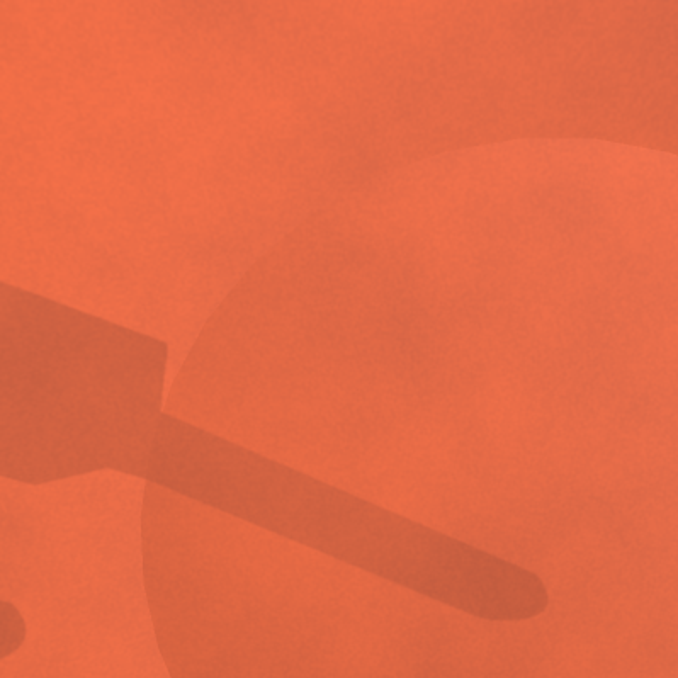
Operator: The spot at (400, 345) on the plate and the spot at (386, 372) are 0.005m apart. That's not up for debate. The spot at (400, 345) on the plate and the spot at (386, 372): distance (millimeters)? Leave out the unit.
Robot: 5
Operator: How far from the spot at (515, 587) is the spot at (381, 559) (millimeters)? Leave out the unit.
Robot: 23
